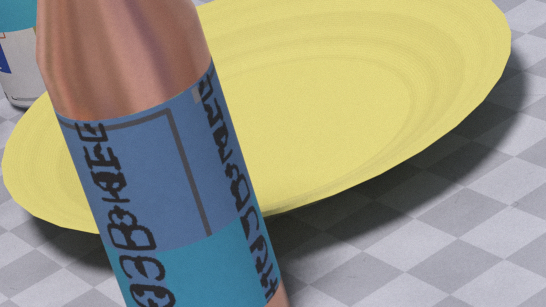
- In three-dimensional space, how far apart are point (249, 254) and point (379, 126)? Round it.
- 13 cm
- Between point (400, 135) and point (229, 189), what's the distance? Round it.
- 13 cm
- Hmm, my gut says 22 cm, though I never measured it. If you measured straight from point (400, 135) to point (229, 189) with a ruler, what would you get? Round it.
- 13 cm
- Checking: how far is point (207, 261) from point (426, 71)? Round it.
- 18 cm
